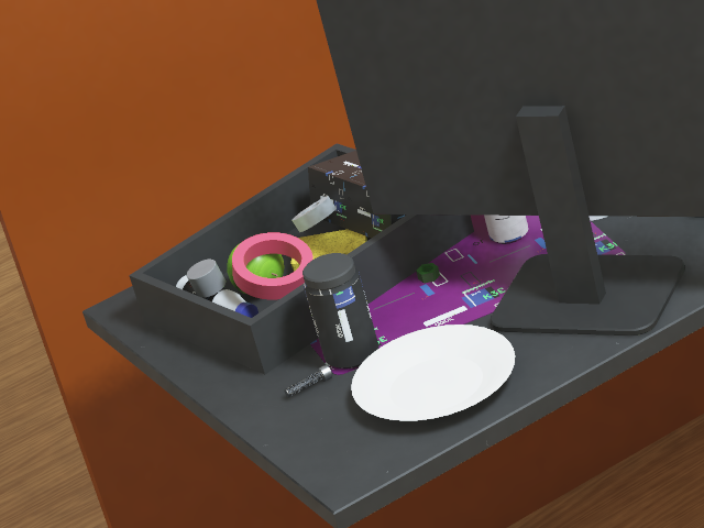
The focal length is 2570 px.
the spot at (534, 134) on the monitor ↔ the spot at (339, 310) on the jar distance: 1 foot
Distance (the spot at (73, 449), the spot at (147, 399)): 3 feet
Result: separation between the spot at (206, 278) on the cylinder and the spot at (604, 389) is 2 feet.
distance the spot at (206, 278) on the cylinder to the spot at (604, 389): 2 feet
